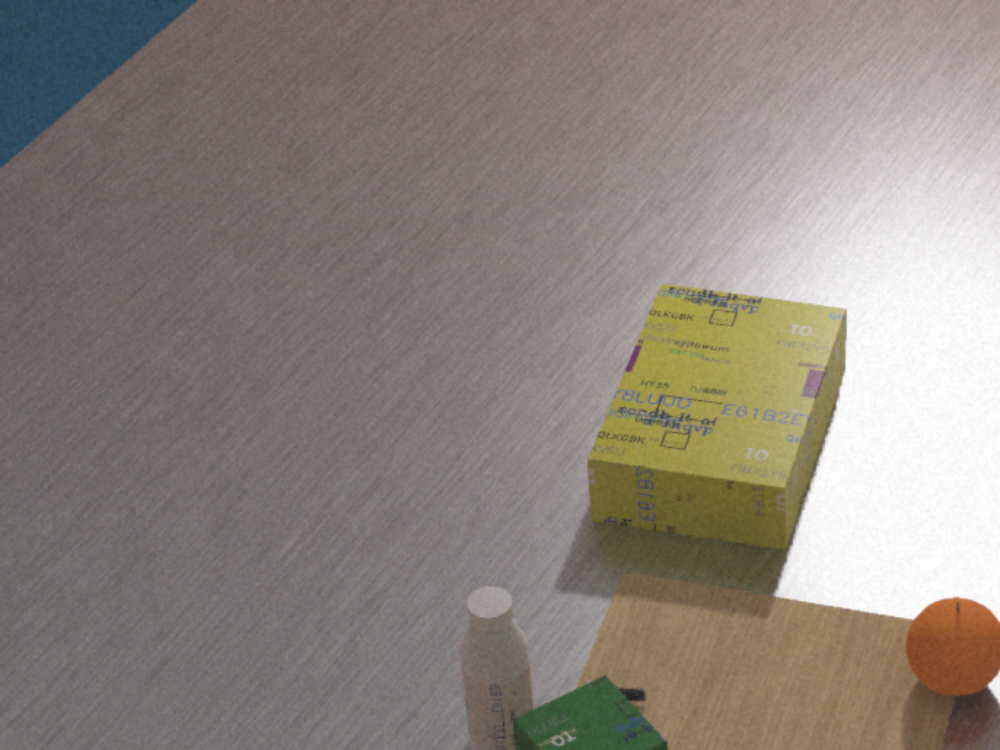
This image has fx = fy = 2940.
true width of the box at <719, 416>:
0.16 m
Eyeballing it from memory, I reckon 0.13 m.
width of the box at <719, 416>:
0.16 m
